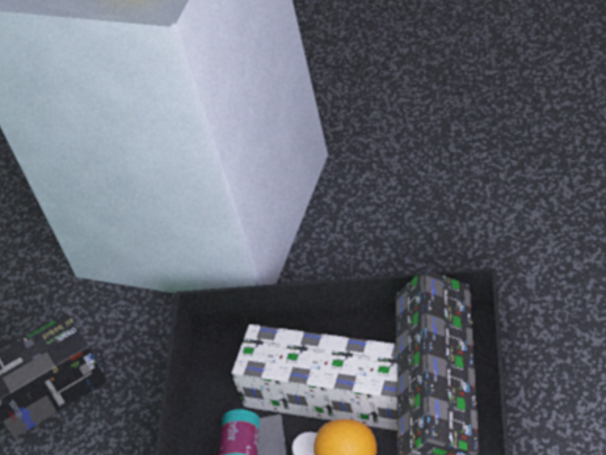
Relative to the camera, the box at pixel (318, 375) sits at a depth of 1.48 m.
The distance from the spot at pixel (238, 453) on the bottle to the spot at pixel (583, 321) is 0.45 m.
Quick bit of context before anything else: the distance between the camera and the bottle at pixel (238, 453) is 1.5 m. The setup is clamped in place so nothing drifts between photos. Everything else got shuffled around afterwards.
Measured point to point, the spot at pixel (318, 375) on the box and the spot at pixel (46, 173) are 0.43 m apart.
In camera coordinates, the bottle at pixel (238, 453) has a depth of 1.5 m.
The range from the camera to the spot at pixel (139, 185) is 1.56 m.
